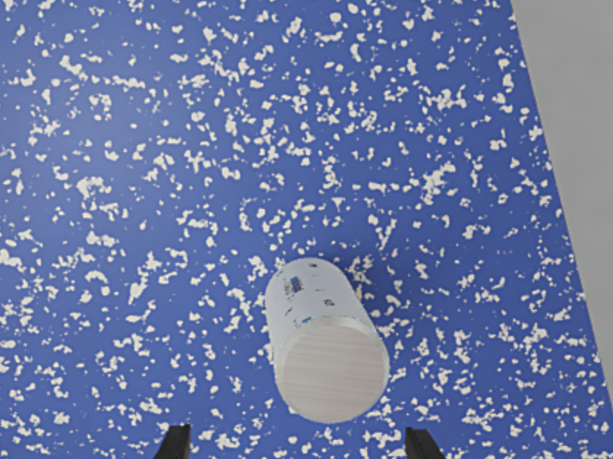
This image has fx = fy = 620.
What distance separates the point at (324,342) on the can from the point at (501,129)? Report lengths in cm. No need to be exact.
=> About 22 cm.
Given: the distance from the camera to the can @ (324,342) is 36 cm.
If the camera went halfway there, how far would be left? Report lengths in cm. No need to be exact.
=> 18 cm.
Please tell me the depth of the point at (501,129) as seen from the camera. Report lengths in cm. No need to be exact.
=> About 47 cm.
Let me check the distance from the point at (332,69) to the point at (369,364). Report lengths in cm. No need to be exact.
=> About 21 cm.
